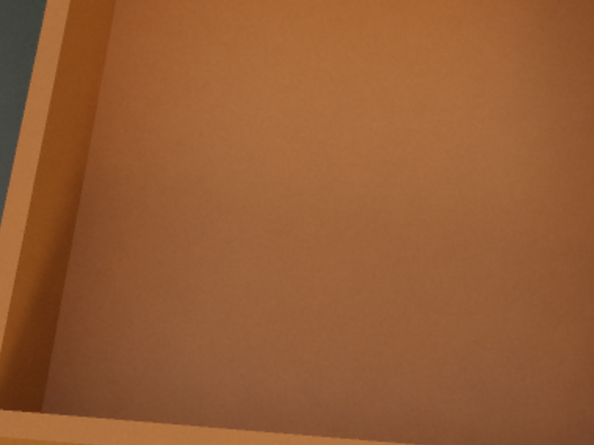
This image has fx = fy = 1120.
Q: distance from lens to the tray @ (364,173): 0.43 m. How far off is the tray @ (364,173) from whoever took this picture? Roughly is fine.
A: 0.43 m.
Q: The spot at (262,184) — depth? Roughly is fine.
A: 0.43 m.
